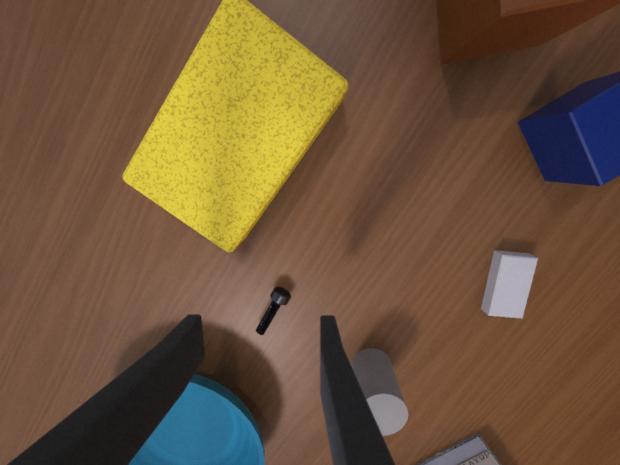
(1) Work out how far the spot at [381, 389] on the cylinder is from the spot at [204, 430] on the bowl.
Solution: 5.1 inches
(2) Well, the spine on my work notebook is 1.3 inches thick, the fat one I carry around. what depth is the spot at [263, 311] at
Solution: 7.6 inches
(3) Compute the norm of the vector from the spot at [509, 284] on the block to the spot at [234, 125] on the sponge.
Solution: 6.5 inches
